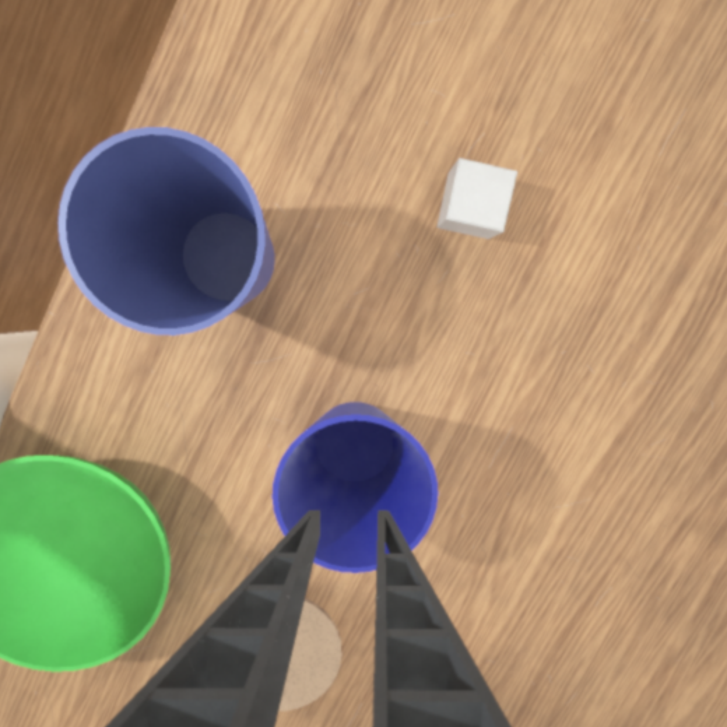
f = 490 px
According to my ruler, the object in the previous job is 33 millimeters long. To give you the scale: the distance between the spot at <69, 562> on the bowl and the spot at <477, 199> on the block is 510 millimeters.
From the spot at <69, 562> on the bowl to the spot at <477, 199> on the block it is 510 millimeters.
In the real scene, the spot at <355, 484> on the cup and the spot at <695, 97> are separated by 477 millimeters, point to point.
